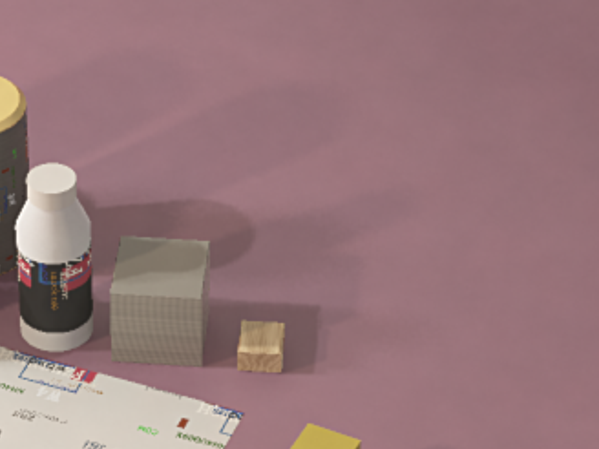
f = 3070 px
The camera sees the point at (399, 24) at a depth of 2.21 metres.
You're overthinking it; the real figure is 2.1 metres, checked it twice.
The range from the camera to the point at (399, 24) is 2.1 metres.
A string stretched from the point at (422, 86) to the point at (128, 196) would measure 0.23 metres.
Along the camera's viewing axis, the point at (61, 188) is 1.77 metres out.
